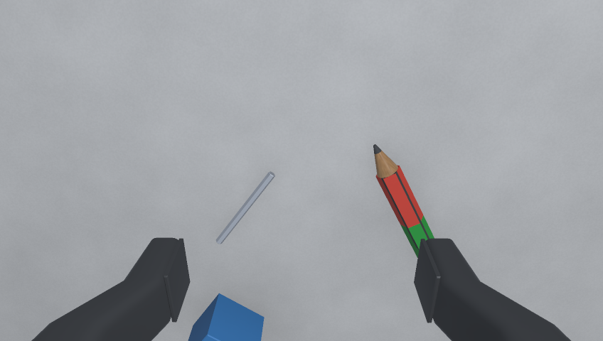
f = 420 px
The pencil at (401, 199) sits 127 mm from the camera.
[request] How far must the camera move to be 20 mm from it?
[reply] That would be 107 mm.
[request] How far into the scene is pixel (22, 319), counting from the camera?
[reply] Depth: 162 mm.
